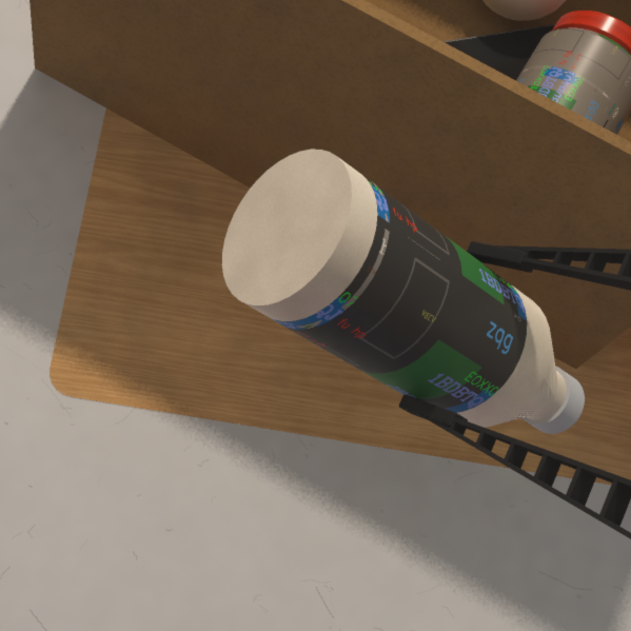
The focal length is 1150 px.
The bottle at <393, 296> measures 63 millimeters across.
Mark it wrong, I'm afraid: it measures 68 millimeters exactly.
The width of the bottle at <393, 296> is 68 millimeters.
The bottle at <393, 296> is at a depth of 464 millimeters.
